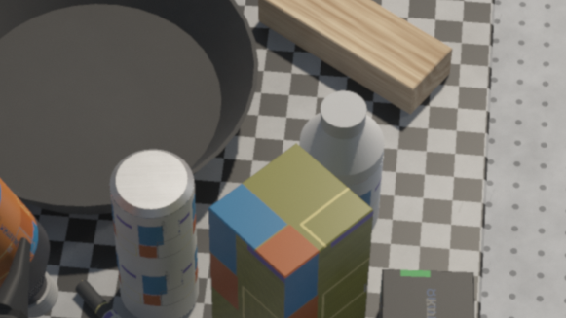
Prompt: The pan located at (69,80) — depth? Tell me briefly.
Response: Roughly 1.53 m.

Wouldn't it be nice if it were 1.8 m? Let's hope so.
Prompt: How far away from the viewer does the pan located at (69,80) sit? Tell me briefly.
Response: Maybe 1.53 m.

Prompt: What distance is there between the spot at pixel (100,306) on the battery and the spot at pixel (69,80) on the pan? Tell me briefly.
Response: 0.2 m or so.

